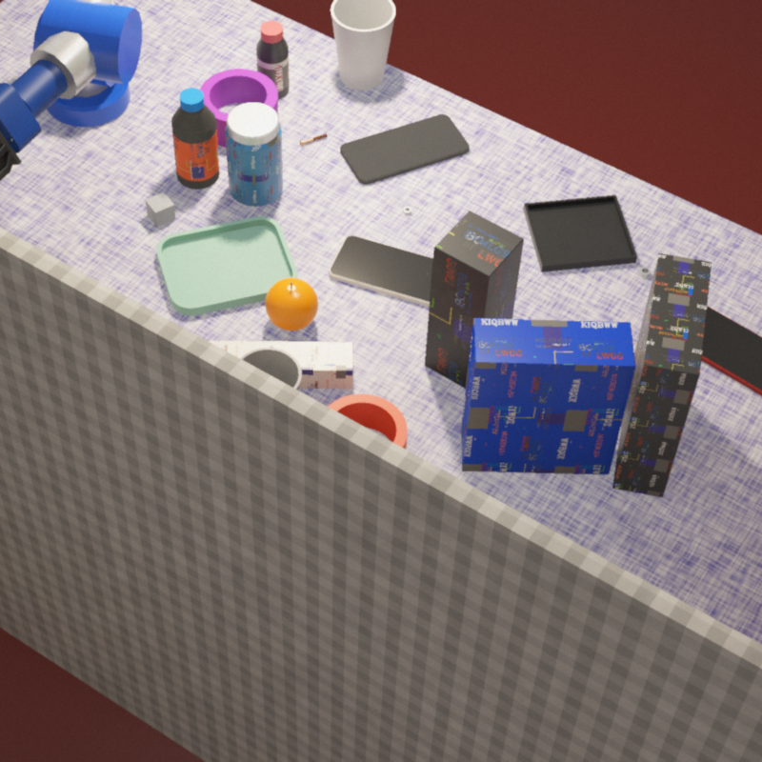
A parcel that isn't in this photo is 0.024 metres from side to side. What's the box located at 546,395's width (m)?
approx. 0.17 metres
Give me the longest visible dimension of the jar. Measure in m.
approx. 0.13 metres
